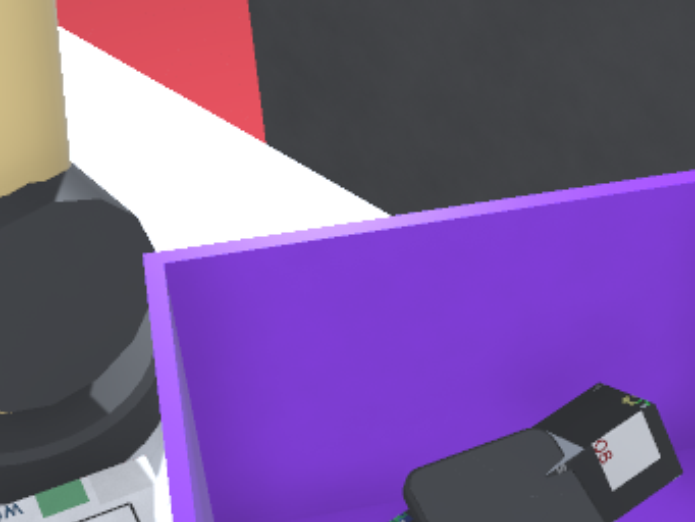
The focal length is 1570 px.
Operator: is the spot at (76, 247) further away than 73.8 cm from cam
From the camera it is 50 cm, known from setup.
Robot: No
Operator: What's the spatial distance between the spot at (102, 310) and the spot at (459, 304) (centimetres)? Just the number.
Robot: 12.2
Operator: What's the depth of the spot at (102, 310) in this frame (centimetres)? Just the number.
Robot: 52.1
